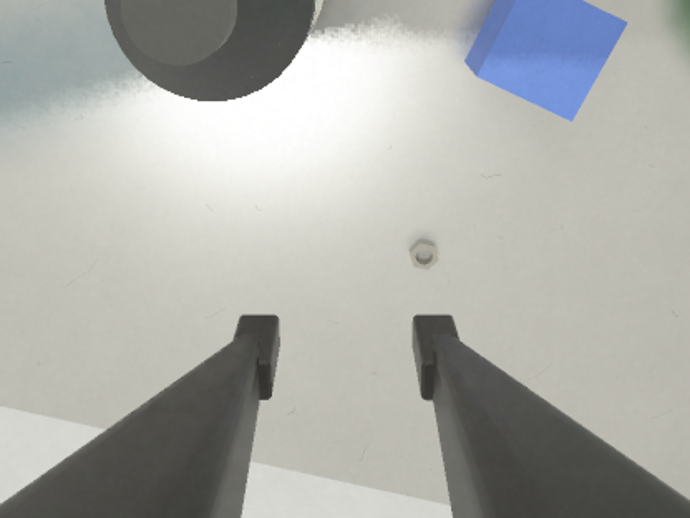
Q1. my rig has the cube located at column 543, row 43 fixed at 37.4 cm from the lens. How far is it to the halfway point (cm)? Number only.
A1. 18.7

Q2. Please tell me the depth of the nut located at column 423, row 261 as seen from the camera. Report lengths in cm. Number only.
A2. 46.2

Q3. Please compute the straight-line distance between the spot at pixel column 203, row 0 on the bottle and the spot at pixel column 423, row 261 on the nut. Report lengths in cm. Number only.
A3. 24.7

